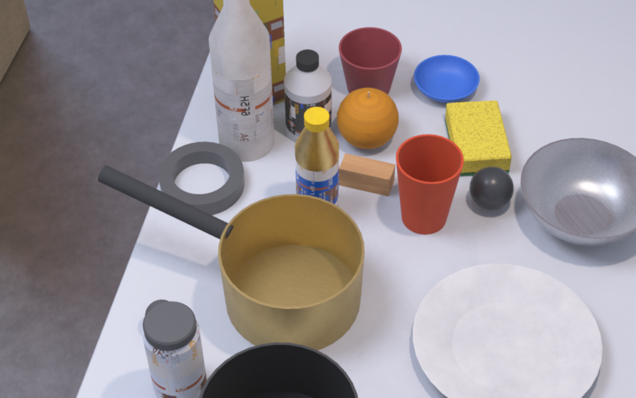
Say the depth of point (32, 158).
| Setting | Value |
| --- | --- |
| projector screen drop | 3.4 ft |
around 8.8 ft

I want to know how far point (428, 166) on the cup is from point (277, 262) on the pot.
around 0.7 ft

